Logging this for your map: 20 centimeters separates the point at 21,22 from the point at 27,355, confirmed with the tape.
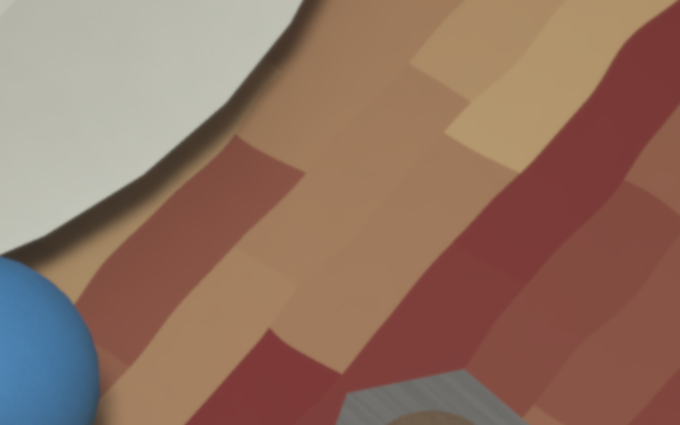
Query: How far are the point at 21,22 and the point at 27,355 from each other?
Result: 20 centimeters.
